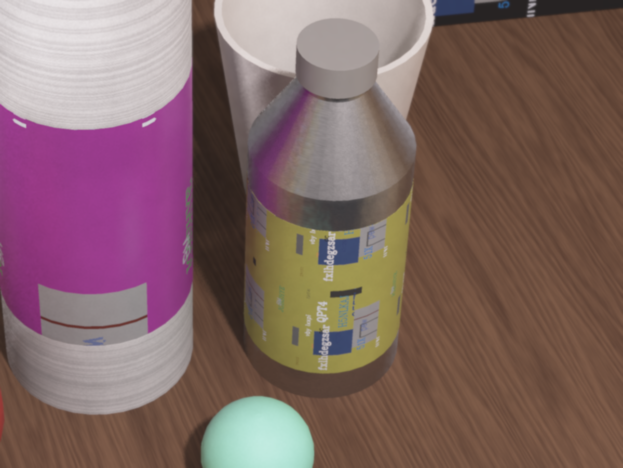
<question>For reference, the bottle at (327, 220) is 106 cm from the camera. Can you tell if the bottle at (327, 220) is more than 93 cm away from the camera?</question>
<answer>Yes</answer>
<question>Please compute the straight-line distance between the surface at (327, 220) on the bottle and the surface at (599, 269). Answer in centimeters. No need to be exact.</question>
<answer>24 cm</answer>
